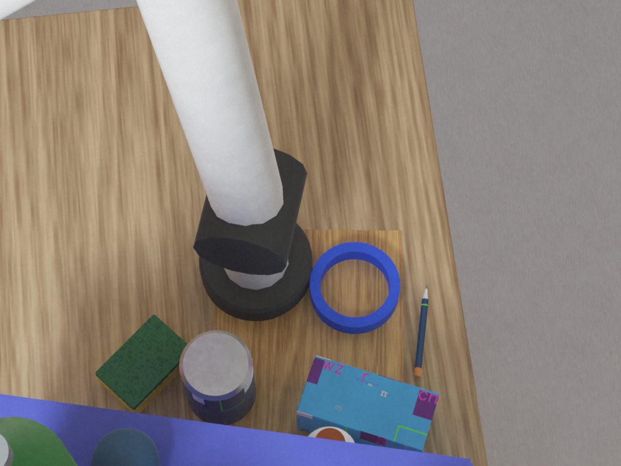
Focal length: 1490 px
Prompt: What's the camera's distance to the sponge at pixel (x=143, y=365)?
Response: That's 5.2ft.

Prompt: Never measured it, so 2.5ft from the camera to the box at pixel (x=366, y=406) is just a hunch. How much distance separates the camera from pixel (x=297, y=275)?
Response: Its depth is about 5.3ft.

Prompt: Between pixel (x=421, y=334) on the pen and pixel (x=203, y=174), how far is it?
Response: About 1.2ft.

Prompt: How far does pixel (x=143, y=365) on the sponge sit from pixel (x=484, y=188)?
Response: They're about 3.5ft apart.

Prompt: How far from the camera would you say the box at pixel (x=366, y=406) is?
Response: Roughly 5ft from the viewpoint.

